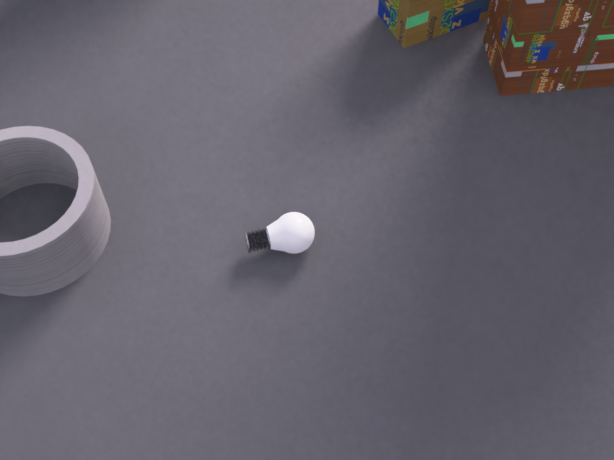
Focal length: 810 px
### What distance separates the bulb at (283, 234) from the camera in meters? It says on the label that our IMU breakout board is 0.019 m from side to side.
It's about 0.489 m away.

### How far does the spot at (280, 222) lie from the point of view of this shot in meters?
0.492 m from the camera.

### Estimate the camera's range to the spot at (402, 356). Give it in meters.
Looks like 0.469 m.

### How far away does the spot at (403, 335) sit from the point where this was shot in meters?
It's 0.476 m away.

